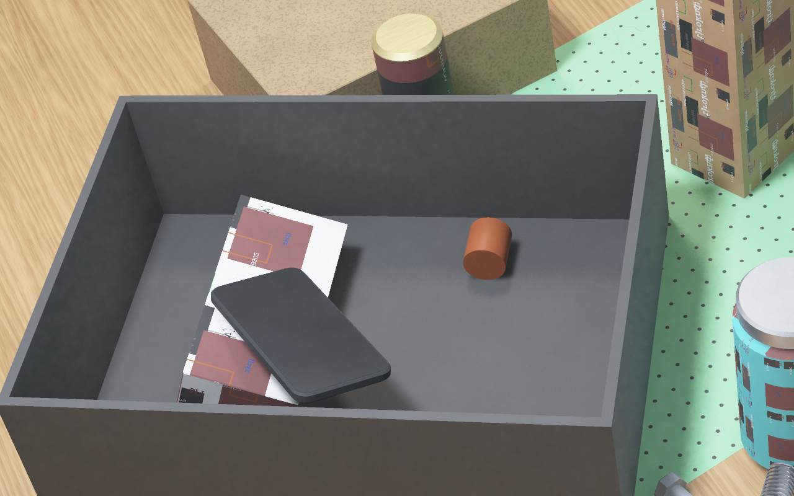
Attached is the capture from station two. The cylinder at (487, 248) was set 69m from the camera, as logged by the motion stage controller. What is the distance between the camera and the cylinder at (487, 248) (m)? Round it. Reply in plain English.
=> 69m can't be right. It looks like about 1.5m.
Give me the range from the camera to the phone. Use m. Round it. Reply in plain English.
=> About 1.4m.
